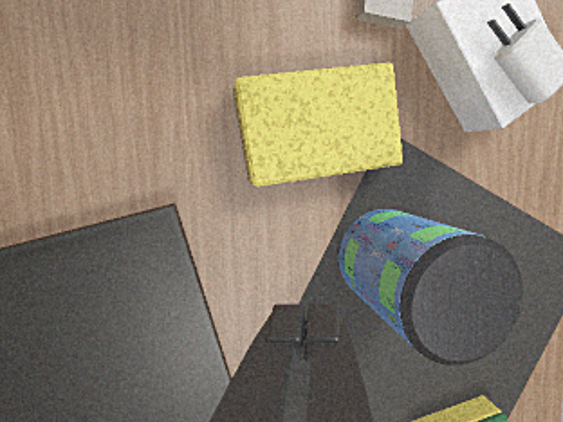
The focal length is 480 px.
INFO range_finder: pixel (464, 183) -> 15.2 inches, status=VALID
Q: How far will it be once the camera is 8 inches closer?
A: 7.2 inches
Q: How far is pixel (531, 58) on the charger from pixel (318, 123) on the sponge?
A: 5.7 inches
